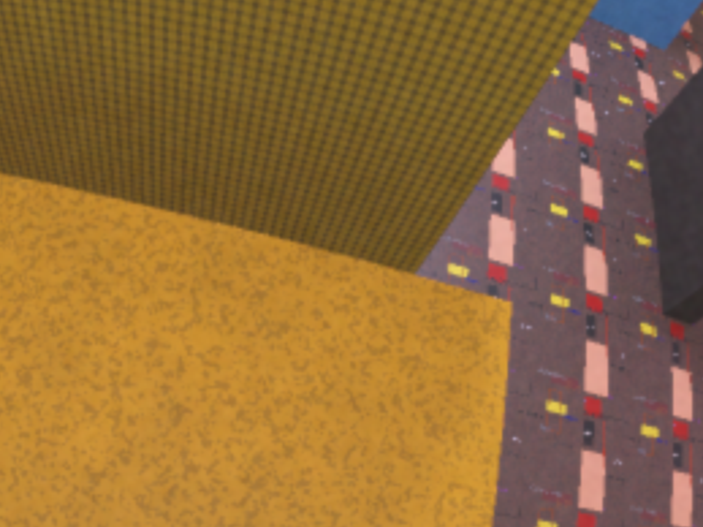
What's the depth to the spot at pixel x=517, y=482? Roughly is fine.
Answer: I'd say 120cm.
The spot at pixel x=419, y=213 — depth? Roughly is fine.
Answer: It's 80cm away.
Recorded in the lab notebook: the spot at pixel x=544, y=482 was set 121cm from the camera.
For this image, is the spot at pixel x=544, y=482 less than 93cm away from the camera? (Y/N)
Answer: N.
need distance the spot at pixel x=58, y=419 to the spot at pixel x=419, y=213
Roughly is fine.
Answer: It comes to 50cm.
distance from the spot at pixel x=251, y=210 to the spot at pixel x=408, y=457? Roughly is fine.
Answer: 47cm
